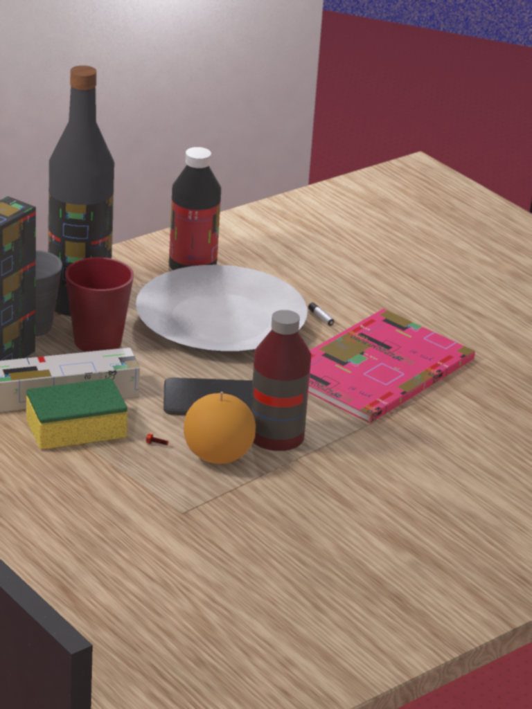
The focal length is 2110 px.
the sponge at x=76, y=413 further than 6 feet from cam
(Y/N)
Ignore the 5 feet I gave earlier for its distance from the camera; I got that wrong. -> Y
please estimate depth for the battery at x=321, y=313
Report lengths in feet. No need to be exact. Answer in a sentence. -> Its depth is about 8 feet.
